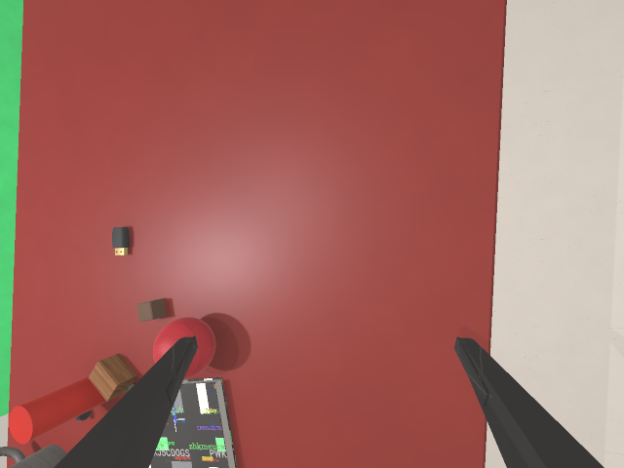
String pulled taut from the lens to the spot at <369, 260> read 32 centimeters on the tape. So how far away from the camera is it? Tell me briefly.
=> The distance between the lens and the spot at <369, 260> is 32 centimeters.
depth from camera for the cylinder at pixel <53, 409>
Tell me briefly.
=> Relative to the camera, the cylinder at pixel <53, 409> sits at a depth of 37.1 centimeters.
